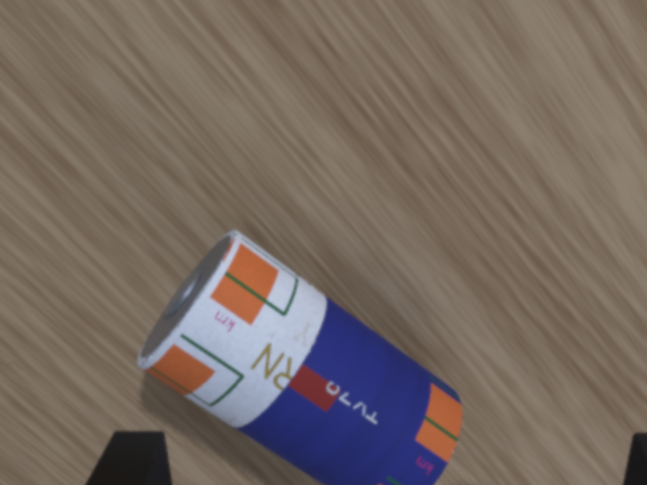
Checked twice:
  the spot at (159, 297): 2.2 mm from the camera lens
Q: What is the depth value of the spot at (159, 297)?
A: I think there's been a mix-up: it looks like 165 mm, not 2.2 mm.
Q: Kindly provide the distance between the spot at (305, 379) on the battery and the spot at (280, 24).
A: 67 mm
